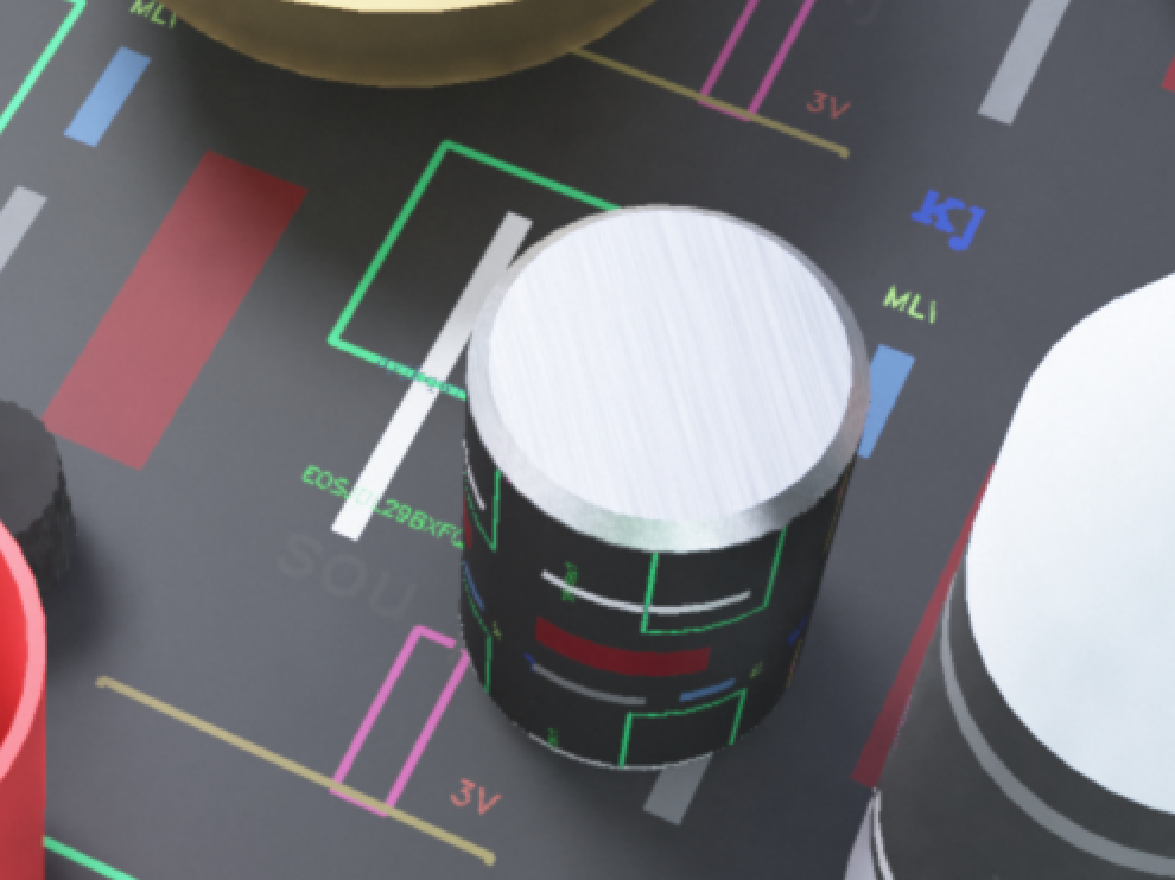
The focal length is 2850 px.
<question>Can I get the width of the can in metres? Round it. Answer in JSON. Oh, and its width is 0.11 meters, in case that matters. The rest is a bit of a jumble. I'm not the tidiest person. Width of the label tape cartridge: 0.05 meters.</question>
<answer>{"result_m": 0.11}</answer>
